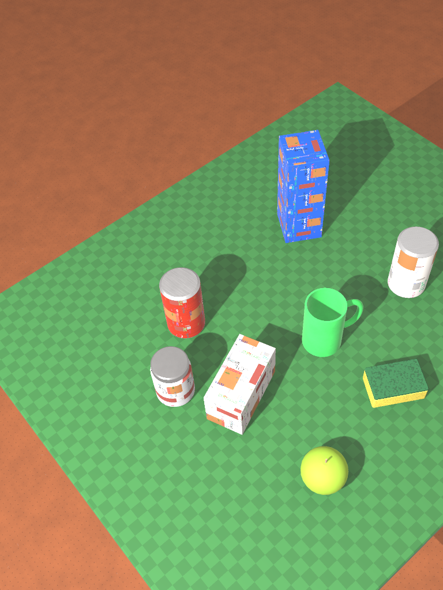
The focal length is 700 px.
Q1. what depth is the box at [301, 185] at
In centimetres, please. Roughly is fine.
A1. 118

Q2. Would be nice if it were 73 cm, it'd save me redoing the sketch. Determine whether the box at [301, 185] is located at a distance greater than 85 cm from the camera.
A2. Yes

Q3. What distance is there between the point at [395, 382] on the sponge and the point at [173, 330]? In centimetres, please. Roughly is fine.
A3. 37

